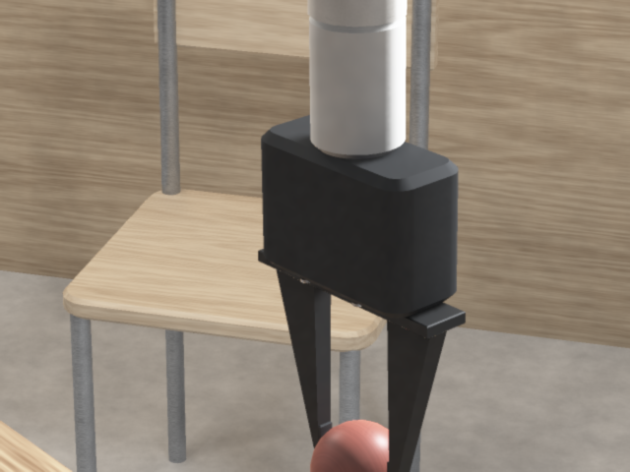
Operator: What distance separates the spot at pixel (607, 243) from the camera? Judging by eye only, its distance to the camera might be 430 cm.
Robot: around 382.8 cm
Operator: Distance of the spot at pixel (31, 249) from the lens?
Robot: around 415 cm
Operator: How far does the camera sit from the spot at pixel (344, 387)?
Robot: around 293.3 cm
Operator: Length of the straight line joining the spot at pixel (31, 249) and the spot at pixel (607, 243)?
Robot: around 108.4 cm
